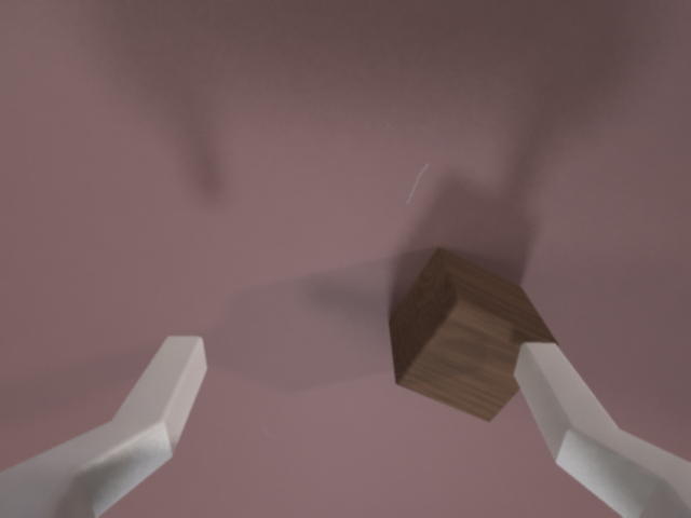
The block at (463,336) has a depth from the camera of 5.1 inches.
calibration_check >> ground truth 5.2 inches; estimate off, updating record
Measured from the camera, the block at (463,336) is 5.2 inches away.
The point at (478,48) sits 5.1 inches from the camera.
